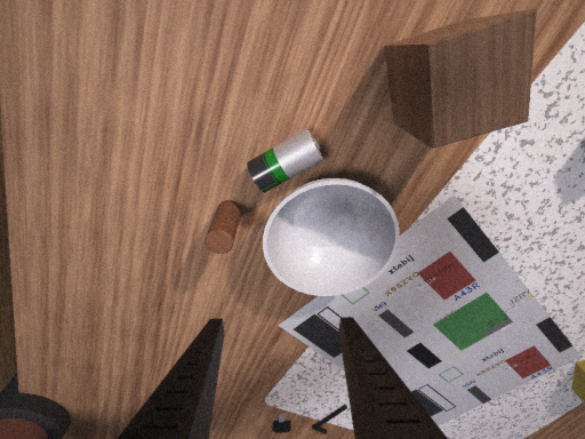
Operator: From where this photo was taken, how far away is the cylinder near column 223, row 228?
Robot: 0.214 m.
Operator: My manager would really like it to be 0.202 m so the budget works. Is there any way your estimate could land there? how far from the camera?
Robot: 0.214 m.
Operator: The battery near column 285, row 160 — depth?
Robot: 0.213 m.
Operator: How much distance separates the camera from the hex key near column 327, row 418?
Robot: 0.404 m.
